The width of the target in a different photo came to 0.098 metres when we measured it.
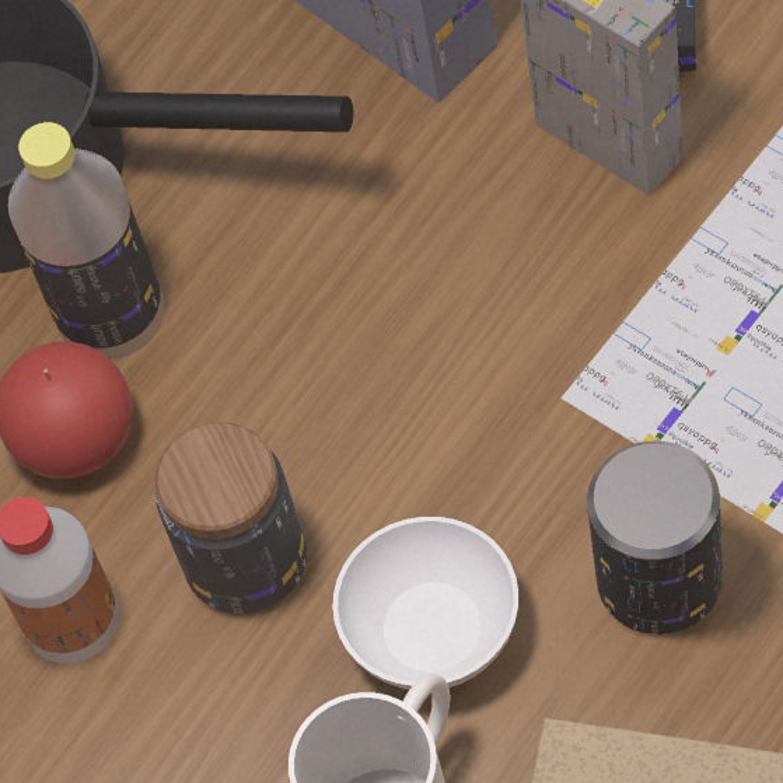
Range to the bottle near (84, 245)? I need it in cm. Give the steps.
Real span ~ 6.8 cm
Opposite edges: (29, 261), (135, 218)
Span in the image = sqrt((135 - 29)**2 + (261 - 218)**2) = 114 px
Focal length ~ 2960 px
Distance from the camera = focal length * real span / span in the image = 2960 * 6.8 / 114 = 176.6 cm
